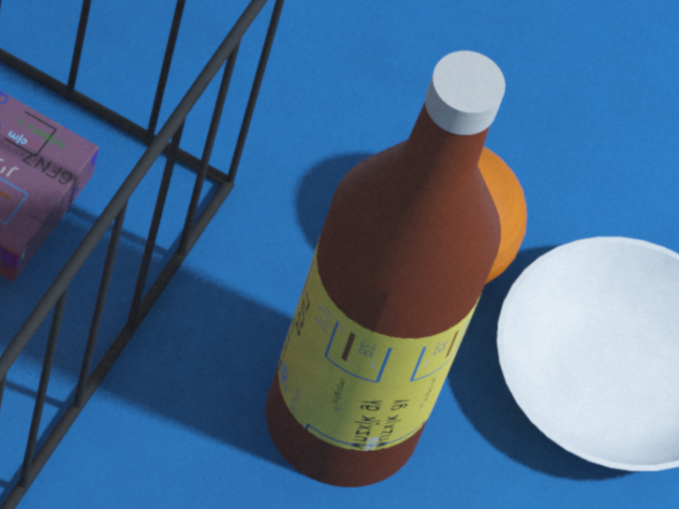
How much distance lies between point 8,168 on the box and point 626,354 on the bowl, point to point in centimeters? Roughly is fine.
Just about 32 cm.
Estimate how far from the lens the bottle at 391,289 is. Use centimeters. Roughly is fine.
It's 147 cm away.
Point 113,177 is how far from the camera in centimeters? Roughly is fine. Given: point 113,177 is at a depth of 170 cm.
It's 170 cm, as stated.
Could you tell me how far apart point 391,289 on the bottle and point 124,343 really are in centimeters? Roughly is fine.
Straight line: 22 cm.
